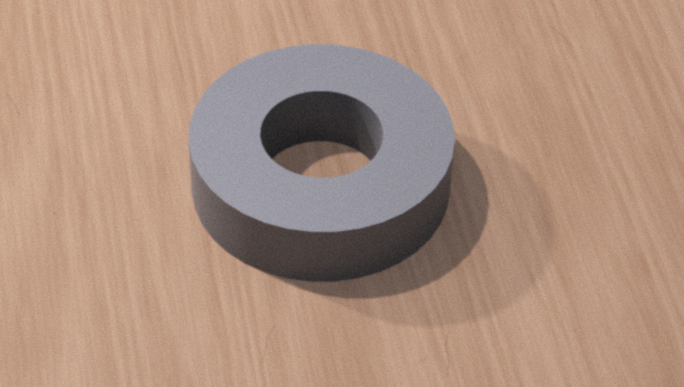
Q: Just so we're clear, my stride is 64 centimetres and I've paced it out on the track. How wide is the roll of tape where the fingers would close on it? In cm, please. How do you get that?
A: Distance ≈ 45.6 cm
Endpoints: (189, 163), (452, 163)
Apparent span = 452 - 189 = 263 px
Focal length ≈ 1780 px
True span = distance · apparent span / focal length = 45.6 · 263 / 1780 = 6.7 cm
